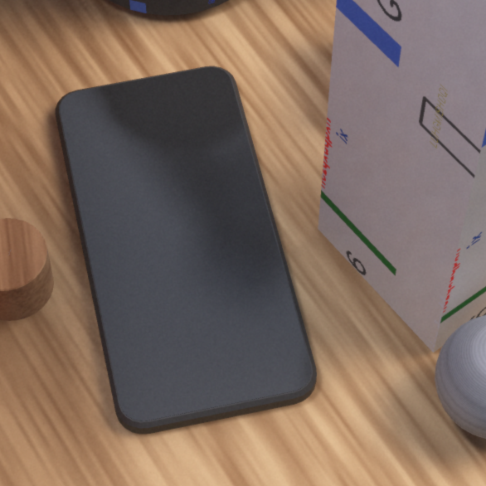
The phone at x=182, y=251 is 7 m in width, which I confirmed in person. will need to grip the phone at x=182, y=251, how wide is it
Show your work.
7 m can't be right, so I'll go by the picture.
Distance from the camera ≈ 56.4 cm
Opposite edges: (86, 267), (276, 228)
Span in the image = √((276 − 86)² + (267 − 228)²) = 194 px
Focal length ≈ 1530 px
Actual span = distance from the camera × span in the image ÷ focal length = 56.4 × 194 ÷ 1530 = 7.2 cm
